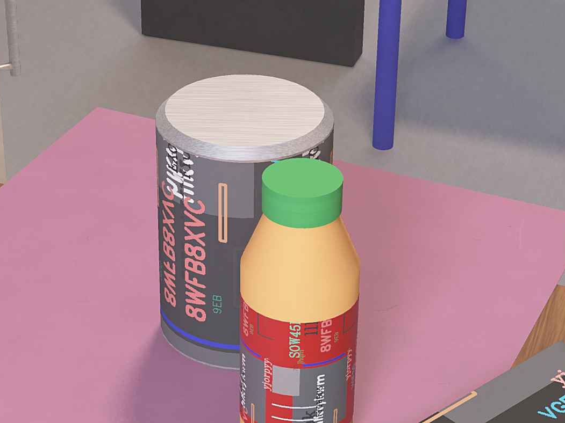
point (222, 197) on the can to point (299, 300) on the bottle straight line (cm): 7.2
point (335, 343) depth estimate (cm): 62
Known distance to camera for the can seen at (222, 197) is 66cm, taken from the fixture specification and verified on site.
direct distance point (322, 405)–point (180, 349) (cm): 9.8
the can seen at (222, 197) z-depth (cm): 66
